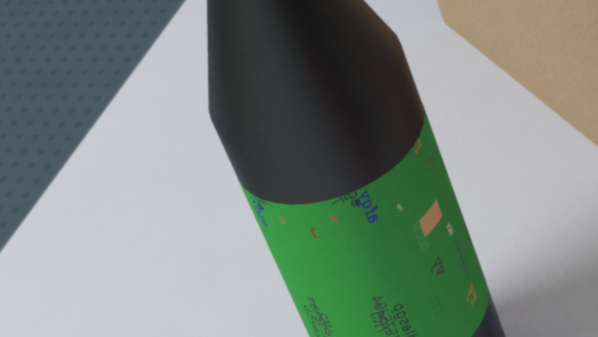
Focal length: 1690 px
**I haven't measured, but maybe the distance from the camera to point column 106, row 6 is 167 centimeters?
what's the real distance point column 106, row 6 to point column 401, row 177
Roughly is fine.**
201 centimeters.

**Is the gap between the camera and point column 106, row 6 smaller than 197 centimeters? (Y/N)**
N.

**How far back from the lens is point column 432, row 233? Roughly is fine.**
50 centimeters.

